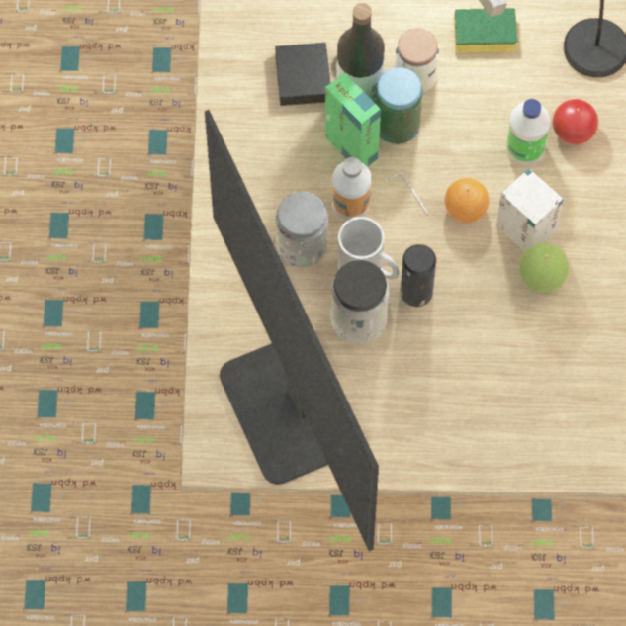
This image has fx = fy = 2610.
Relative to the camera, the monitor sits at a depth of 395 cm.
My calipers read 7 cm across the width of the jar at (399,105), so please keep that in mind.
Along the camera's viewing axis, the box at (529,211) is 411 cm out.
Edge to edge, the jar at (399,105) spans 7 cm.
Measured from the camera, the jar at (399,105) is 418 cm away.
